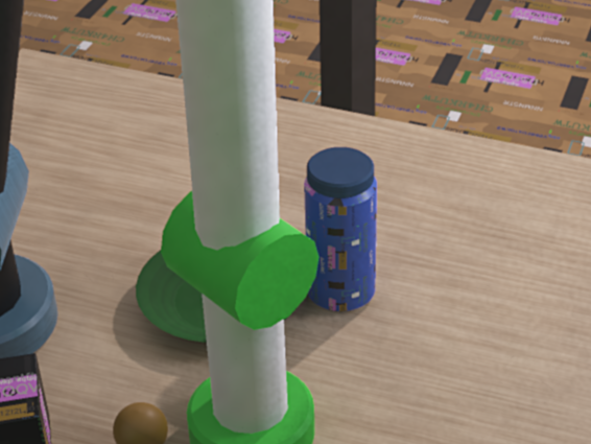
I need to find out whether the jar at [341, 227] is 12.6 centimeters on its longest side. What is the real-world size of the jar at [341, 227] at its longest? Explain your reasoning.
Depth ≈ 112.8 cm
Opposite edges: (340, 146), (340, 310)
Apparent size = 310 - 146 = 164 px
Focal length ≈ 1300 px
Actual size = depth * apparent size / focal length = 112.8 * 164 / 1300 = 14.2 cm
